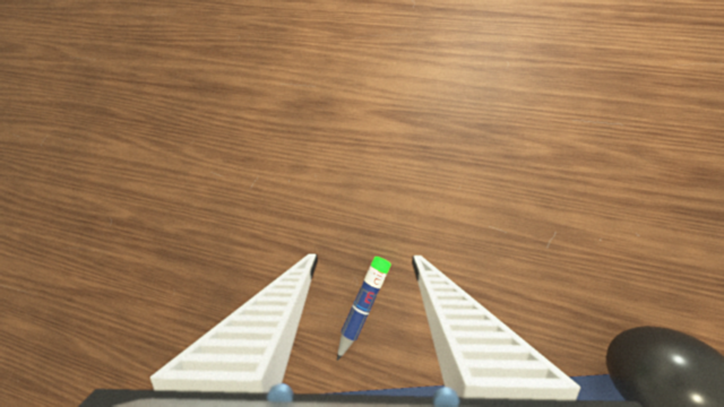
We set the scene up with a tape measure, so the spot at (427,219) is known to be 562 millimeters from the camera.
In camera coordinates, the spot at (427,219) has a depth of 562 millimeters.
